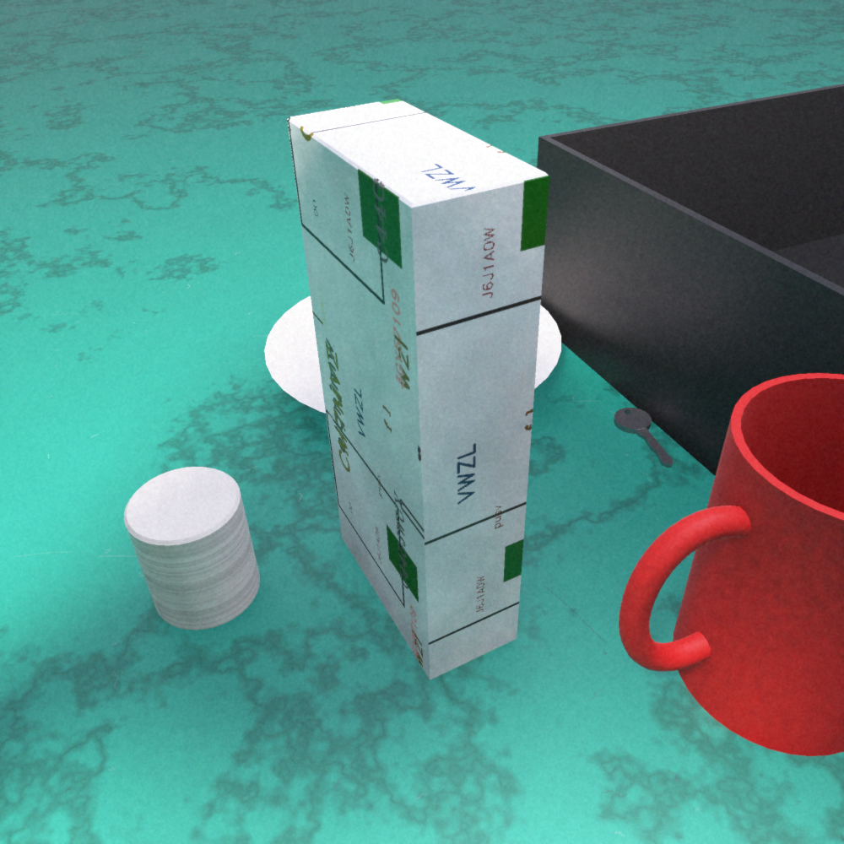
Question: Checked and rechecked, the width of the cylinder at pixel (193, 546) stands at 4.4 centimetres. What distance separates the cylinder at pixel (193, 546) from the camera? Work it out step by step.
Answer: True span ≈ 4.4 cm, as given
Edge pixels: (141, 567), (248, 528)
Span in pixels = √((248 − 141)² + (567 − 528)²) = 114 px
Focal length ≈ 760 px
Depth = focal length × true span ÷ span in pixels = 760 × 4.4 ÷ 114 = 29.3 cm
